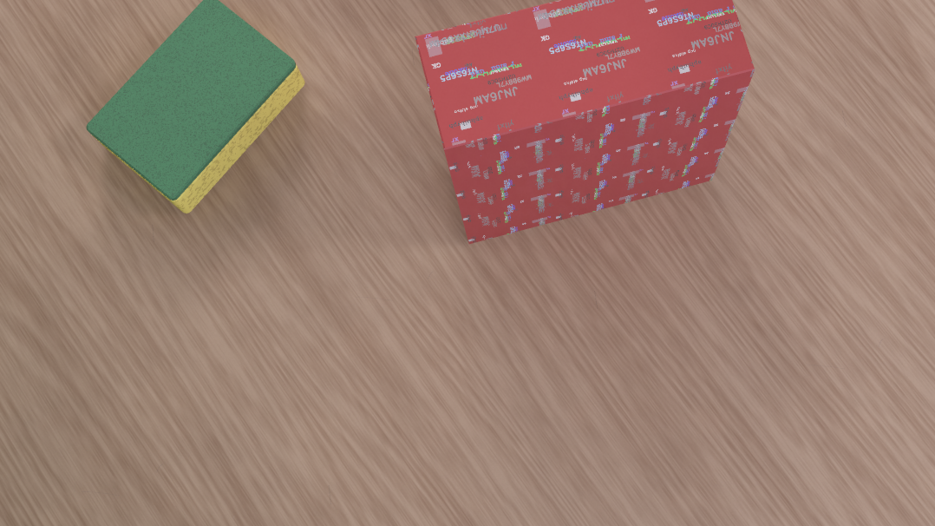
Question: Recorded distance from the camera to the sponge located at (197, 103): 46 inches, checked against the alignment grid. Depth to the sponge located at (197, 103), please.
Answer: 46 inches

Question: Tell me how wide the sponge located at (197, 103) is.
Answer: 4.1 inches

